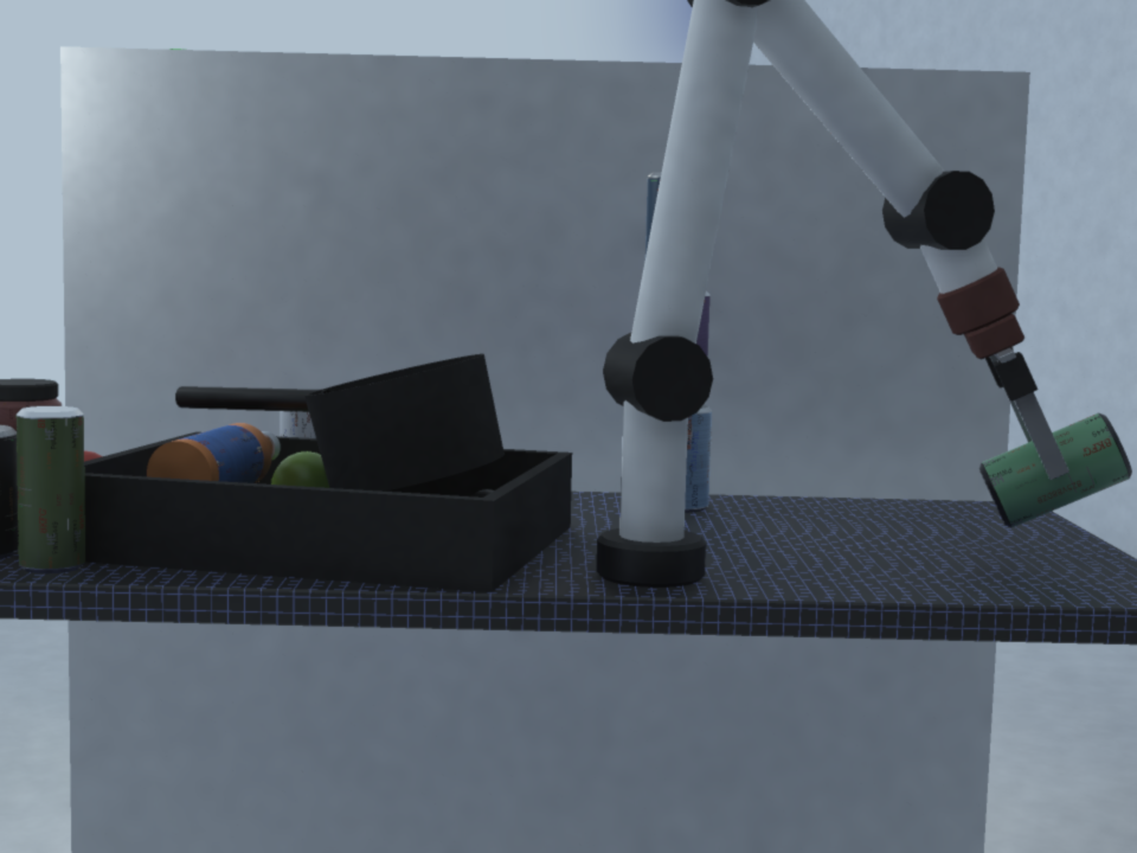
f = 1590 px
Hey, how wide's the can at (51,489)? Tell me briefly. Maybe 0.05 m.
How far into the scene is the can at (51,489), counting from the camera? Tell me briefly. Close to 1.3 m.
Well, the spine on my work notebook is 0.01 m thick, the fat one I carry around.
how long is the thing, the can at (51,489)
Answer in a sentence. It measures roughly 0.14 m.
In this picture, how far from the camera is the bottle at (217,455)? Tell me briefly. Maybe 1.38 m.
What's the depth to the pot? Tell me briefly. Approximately 1.39 m.
